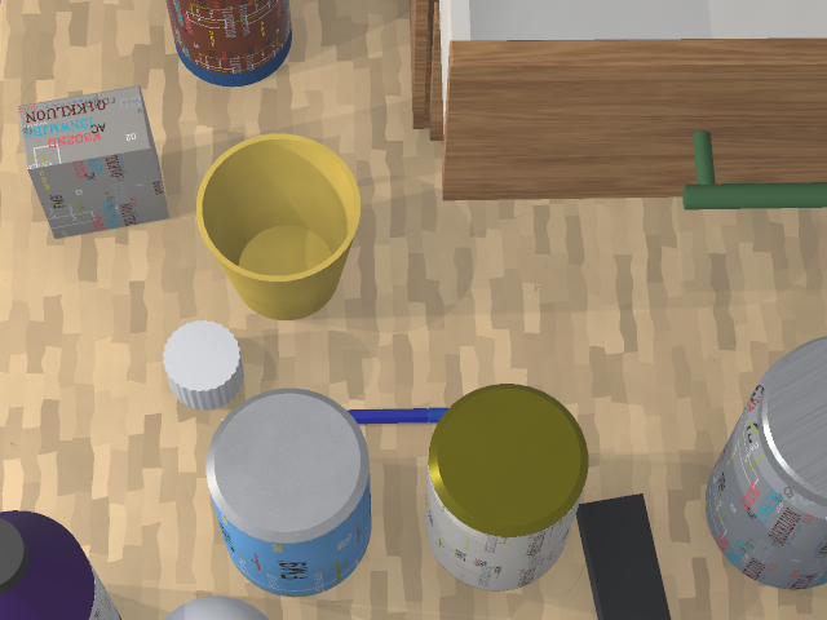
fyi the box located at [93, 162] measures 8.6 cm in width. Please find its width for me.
8.6 cm
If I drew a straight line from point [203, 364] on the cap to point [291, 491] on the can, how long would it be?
18.2 cm
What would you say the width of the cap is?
5.2 cm
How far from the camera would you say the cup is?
140.6 cm
